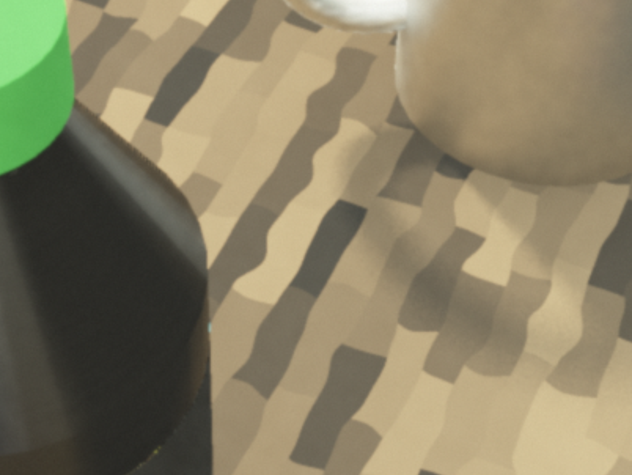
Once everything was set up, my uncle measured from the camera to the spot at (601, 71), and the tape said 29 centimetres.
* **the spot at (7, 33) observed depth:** 15 centimetres
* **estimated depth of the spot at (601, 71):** 29 centimetres
